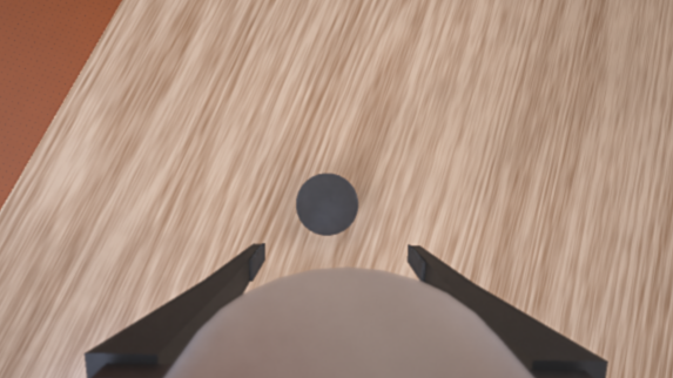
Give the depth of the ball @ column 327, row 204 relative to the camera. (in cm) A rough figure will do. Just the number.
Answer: 20
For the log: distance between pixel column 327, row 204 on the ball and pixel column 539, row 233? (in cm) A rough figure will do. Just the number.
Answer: 18
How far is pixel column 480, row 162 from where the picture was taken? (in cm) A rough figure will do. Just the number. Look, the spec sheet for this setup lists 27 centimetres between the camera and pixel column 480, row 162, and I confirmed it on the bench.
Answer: 27
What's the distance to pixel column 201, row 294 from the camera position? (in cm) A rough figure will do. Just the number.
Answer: 10
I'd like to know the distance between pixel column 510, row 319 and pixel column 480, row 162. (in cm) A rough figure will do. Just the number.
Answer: 20
